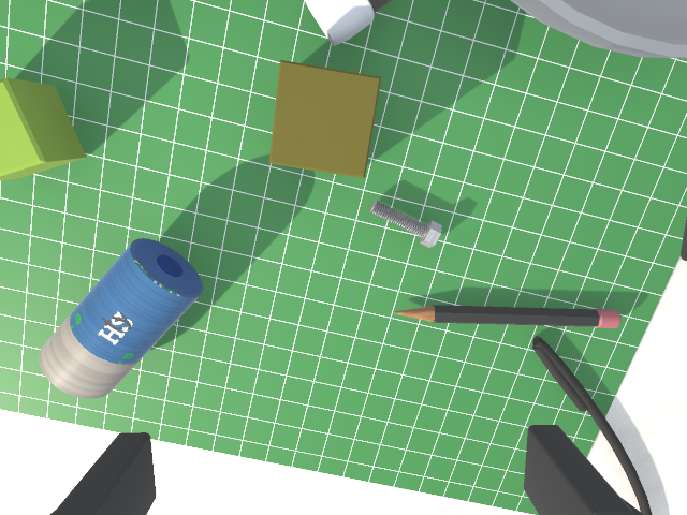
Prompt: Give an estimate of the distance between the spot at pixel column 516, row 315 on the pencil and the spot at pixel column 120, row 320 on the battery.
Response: ~16.1 cm

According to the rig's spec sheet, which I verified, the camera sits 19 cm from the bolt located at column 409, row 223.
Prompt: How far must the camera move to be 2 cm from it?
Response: 17 cm

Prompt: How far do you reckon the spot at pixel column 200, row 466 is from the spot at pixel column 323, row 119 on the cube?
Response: ~18.2 cm

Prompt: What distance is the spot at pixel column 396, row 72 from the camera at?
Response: ~18 cm

